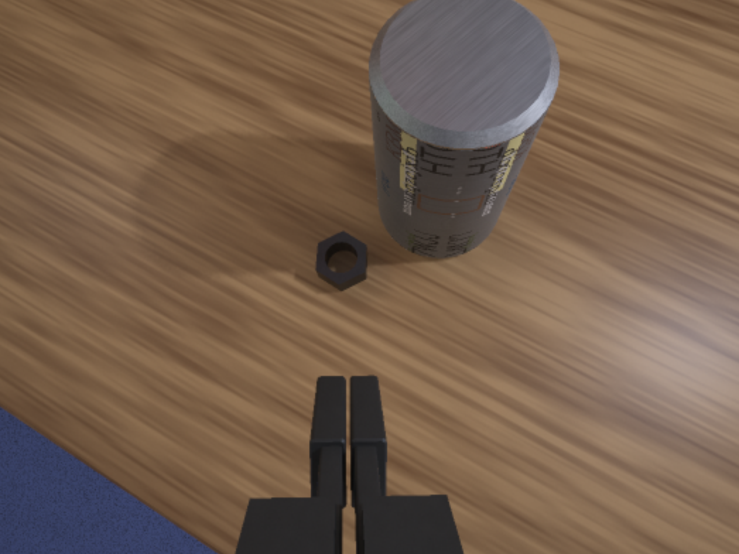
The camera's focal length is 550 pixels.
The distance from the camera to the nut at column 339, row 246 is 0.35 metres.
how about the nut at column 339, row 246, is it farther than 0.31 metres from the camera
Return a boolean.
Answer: True
